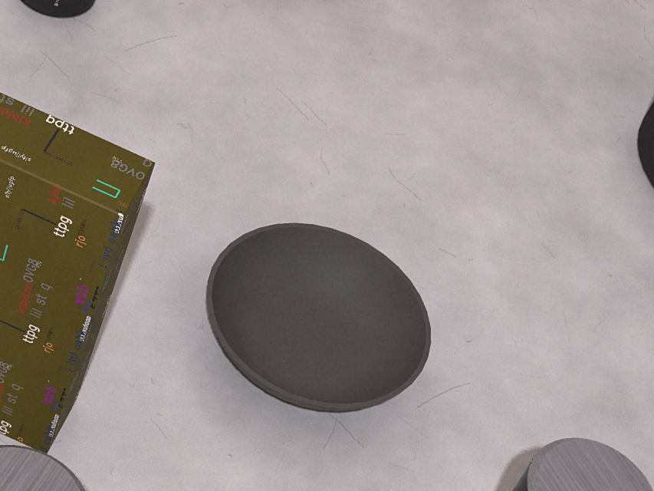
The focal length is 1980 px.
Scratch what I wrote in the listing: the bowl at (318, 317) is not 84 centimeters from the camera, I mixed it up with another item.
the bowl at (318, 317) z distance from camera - 111 centimeters
